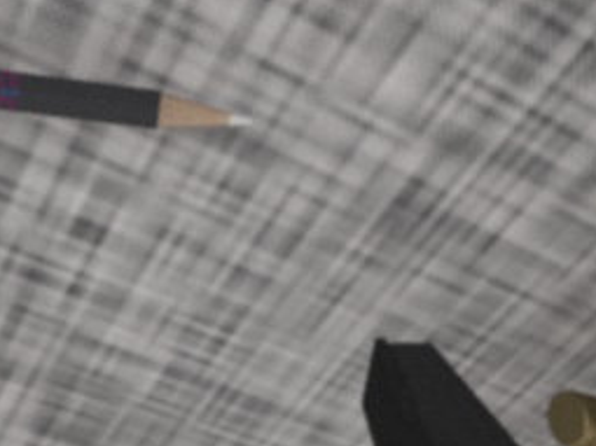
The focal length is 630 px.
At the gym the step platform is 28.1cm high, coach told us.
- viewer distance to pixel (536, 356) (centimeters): 15.4
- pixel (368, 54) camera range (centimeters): 10.6
